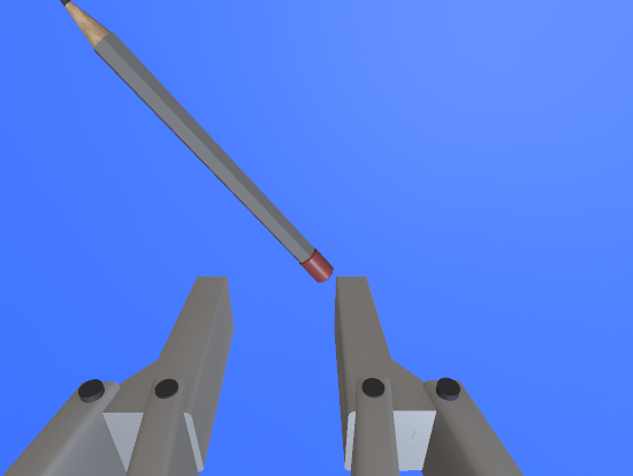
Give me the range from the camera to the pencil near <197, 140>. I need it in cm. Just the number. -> 15.6
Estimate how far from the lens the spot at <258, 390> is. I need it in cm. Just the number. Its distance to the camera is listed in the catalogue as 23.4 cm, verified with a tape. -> 23.4
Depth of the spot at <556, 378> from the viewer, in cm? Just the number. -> 23
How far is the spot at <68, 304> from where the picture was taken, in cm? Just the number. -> 20.5
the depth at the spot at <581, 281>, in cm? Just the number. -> 19.9
